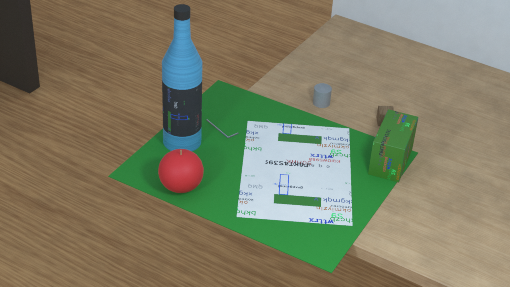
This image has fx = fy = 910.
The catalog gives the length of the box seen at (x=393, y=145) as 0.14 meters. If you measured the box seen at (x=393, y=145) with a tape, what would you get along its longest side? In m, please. 0.14 meters.
